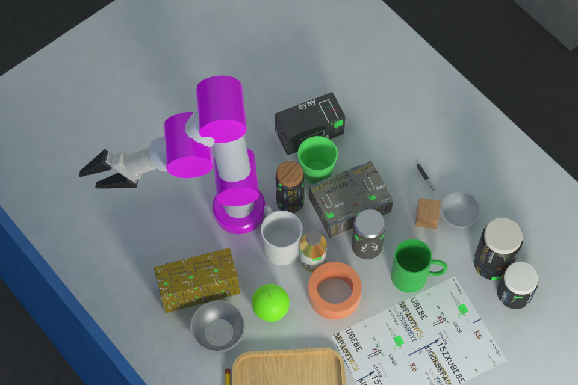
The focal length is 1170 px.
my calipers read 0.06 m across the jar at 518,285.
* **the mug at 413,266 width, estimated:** 0.09 m.
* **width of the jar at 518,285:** 0.06 m.
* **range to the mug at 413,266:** 2.07 m.
